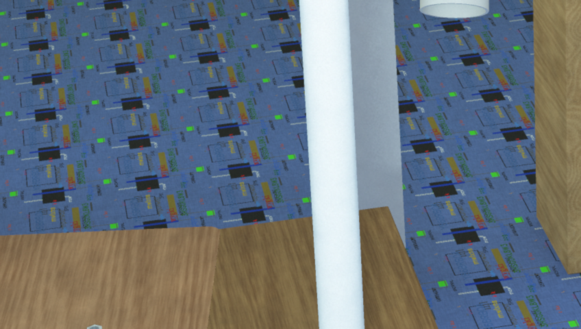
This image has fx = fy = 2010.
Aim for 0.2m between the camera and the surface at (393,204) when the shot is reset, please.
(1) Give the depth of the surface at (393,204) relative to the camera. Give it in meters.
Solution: 3.6m
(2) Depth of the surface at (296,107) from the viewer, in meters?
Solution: 4.37m
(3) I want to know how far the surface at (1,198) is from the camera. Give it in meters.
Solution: 4.09m
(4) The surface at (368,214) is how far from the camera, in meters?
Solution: 2.4m
